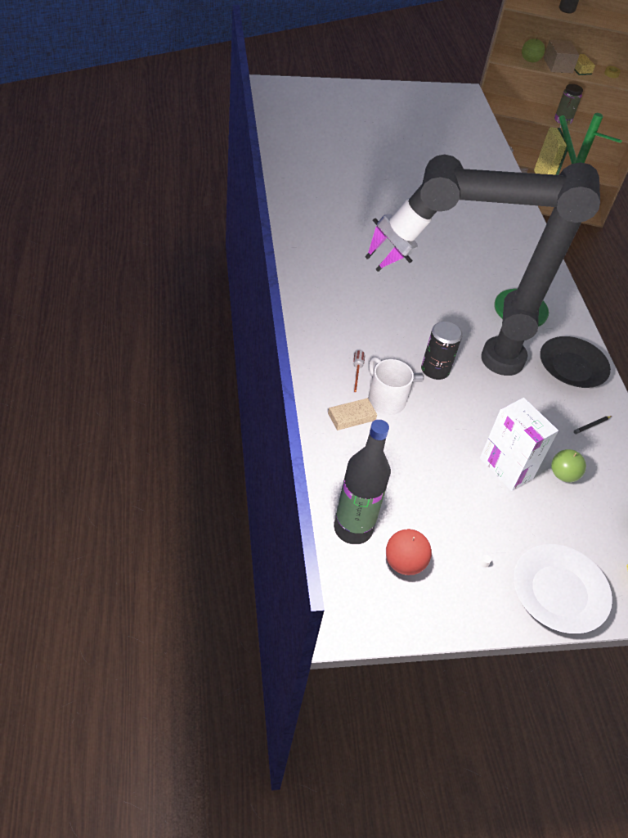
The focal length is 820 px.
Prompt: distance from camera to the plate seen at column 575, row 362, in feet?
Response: Estimated at 6.3 feet.

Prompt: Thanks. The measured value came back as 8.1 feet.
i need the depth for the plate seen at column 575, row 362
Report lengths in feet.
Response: The camera is 8.1 feet from the plate seen at column 575, row 362.

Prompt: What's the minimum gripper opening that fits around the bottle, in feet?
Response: 0.3 feet

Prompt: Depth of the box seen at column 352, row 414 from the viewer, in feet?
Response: Depth: 7.3 feet.

